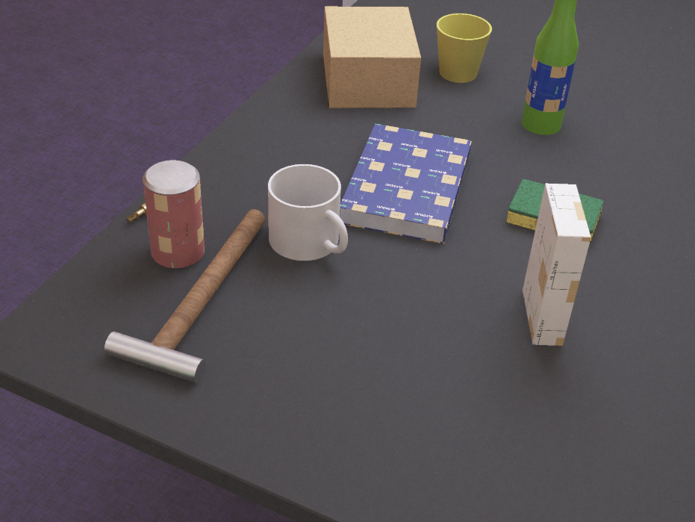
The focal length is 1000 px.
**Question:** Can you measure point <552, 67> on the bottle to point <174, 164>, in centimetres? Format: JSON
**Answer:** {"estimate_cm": 57.1}

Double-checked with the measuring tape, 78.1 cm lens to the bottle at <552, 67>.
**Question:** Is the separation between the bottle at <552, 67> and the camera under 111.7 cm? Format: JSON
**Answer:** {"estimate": true}

